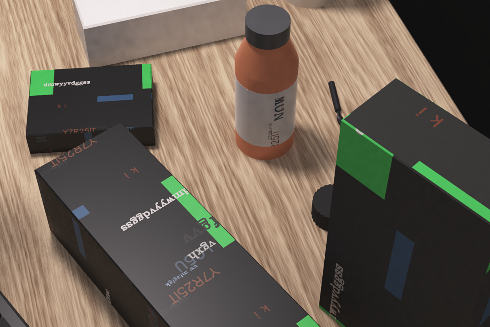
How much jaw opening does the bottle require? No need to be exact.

4 centimeters

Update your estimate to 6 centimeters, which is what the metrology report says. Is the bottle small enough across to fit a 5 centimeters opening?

nope

